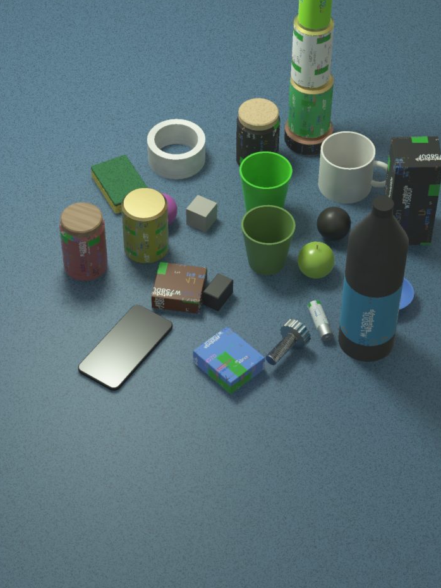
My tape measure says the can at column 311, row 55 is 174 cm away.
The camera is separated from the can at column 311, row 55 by 174 cm.
